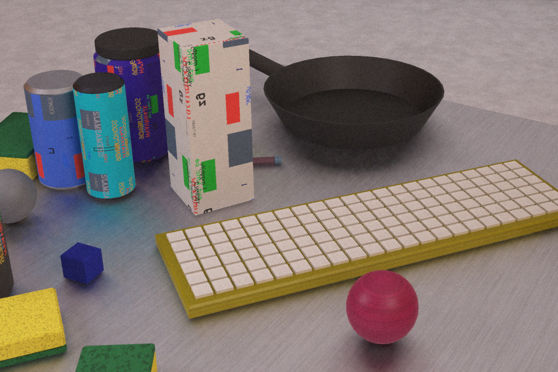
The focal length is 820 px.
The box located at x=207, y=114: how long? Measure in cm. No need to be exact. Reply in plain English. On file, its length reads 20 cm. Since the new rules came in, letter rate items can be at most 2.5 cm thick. Along its longest axis, the box located at x=207, y=114 measures 20 cm.
